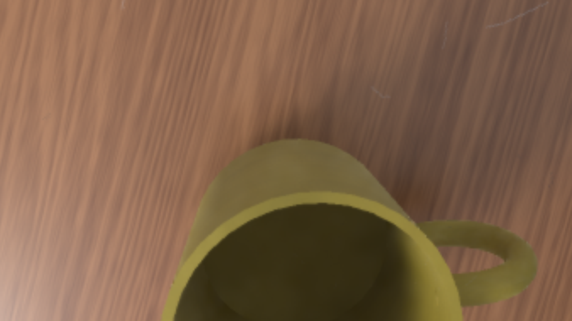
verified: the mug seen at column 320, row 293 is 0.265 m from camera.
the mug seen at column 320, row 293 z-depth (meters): 0.265
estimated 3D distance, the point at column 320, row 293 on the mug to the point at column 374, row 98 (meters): 0.081
